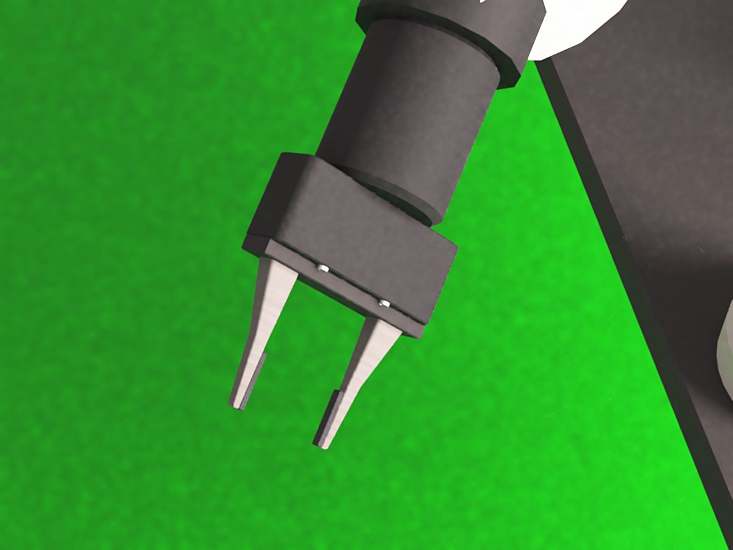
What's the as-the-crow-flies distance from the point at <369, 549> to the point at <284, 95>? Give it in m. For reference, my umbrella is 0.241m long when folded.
0.813m
